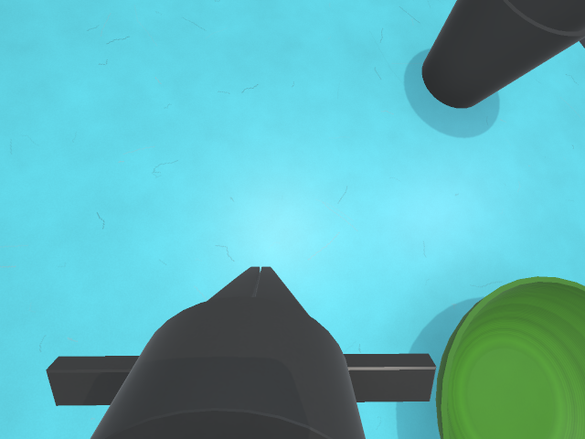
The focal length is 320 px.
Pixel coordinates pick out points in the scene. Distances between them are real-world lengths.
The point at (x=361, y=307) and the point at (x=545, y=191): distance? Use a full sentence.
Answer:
The point at (x=361, y=307) and the point at (x=545, y=191) are 179 millimeters apart.
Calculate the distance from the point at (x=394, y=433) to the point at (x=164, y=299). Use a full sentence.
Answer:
The 3D distance between the point at (x=394, y=433) and the point at (x=164, y=299) comes to 157 millimeters.
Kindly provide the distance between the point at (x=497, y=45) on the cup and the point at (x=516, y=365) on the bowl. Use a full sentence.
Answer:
Taking depth into account, the point at (x=497, y=45) on the cup and the point at (x=516, y=365) on the bowl are 201 millimeters apart.
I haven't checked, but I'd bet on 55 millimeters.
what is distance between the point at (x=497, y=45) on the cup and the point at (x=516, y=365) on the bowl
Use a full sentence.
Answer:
A straight line from the point at (x=497, y=45) on the cup to the point at (x=516, y=365) on the bowl would be 201 millimeters long.
